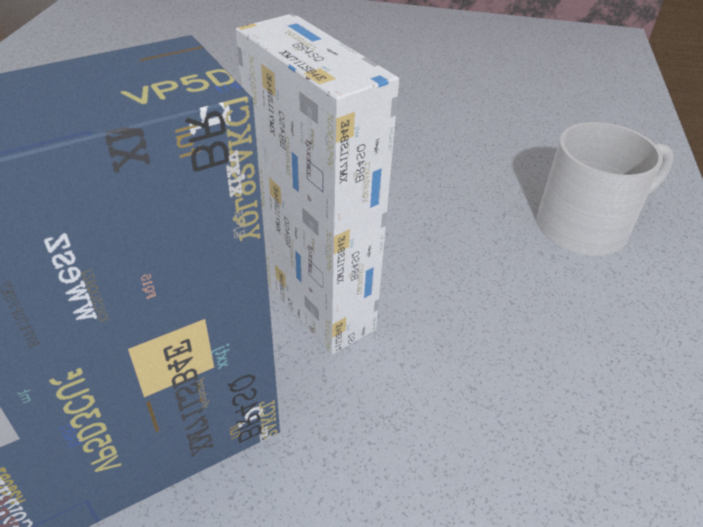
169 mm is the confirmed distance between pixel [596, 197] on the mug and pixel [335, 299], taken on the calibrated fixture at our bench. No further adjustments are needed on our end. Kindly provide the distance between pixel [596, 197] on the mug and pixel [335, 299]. 169 mm
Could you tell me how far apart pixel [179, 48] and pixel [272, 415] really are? 159 mm
